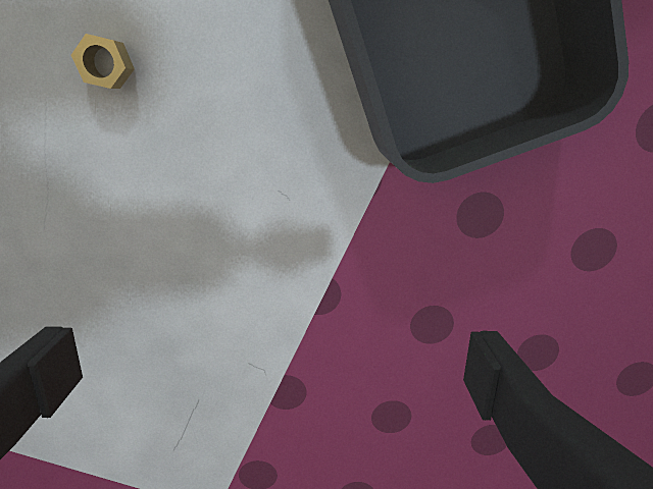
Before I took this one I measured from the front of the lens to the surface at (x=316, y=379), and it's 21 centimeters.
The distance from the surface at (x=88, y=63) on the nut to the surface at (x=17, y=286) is 10.3 centimeters.
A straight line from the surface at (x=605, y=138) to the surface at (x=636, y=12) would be 4.5 centimeters long.
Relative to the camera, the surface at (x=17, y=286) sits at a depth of 18.9 centimeters.
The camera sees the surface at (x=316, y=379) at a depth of 21 centimeters.
